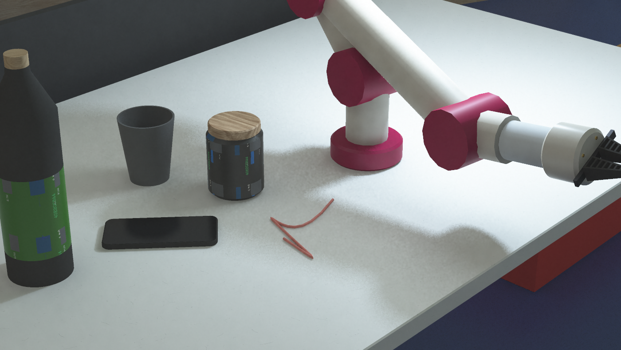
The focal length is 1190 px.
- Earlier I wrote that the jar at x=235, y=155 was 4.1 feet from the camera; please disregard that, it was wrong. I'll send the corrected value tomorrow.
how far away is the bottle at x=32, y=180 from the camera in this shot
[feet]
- 4.9 feet
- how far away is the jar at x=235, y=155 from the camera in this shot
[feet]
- 5.7 feet
